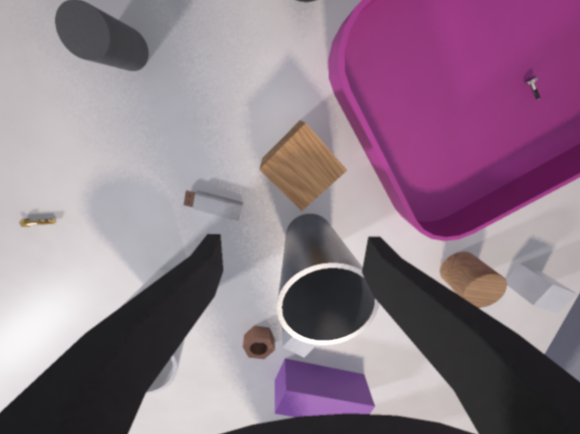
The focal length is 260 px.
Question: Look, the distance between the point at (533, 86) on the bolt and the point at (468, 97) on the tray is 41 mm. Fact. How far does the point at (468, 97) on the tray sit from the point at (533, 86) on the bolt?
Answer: 41 mm.

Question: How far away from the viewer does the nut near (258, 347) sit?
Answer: Around 261 mm.

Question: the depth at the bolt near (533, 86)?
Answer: Around 178 mm.

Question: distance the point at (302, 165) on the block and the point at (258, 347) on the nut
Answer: Around 197 mm.

